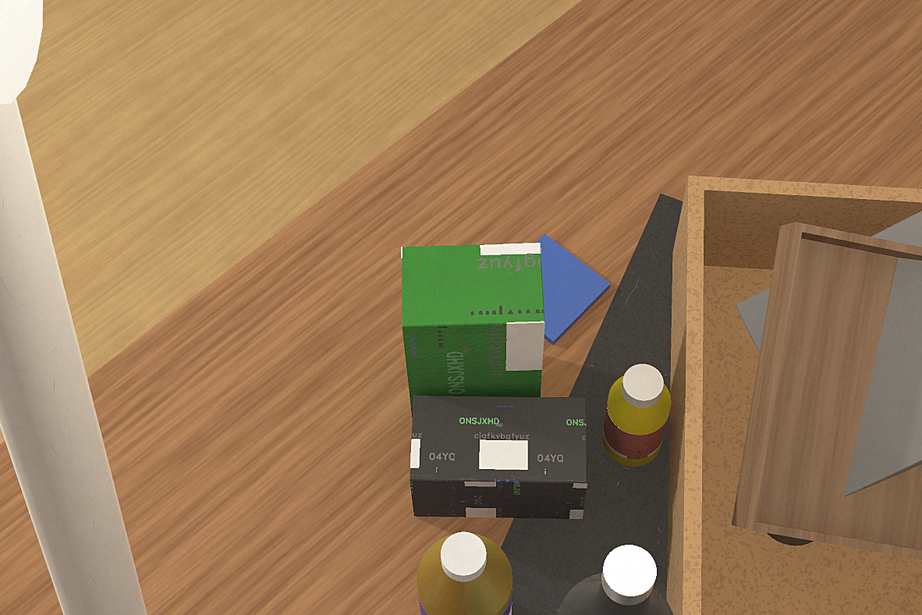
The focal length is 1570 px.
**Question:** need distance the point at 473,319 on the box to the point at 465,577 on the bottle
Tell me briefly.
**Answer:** approx 18.4 cm

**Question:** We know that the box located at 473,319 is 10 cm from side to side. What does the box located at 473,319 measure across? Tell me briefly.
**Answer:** 10 cm wide.

